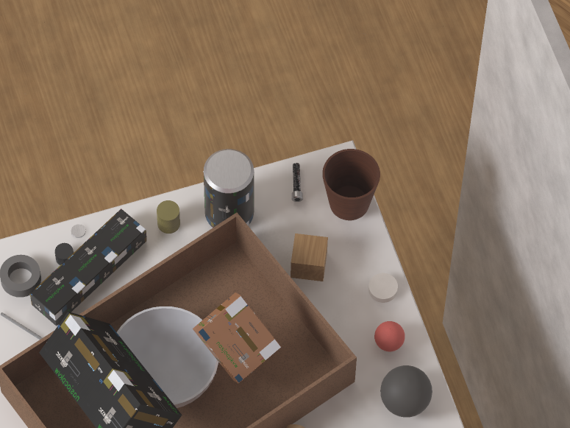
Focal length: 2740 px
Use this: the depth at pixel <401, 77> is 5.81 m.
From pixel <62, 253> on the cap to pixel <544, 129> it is 0.84 m.
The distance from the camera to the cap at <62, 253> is 4.58 m.
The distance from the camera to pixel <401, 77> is 5.81 m.
